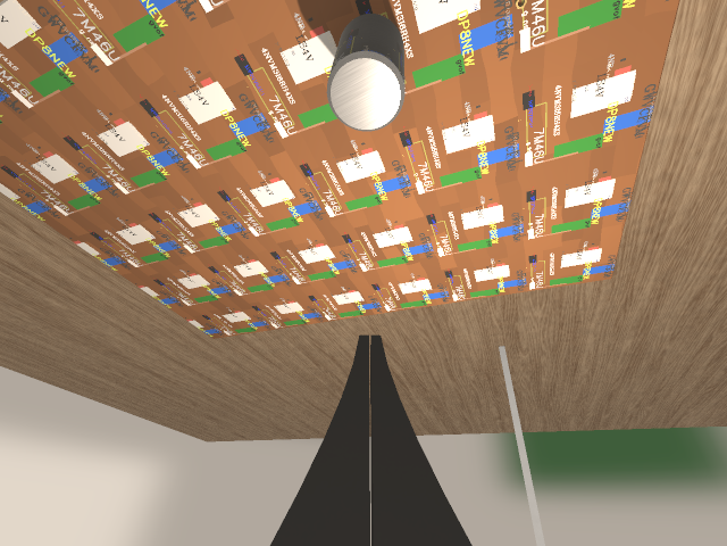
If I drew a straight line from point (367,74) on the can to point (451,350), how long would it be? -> It comes to 244 cm.
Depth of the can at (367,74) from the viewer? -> It's roughly 31.2 cm from the lens.
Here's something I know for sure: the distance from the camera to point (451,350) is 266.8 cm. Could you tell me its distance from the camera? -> From what you told me, 266.8 cm.
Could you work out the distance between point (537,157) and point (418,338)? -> Straight line: 214.3 cm.
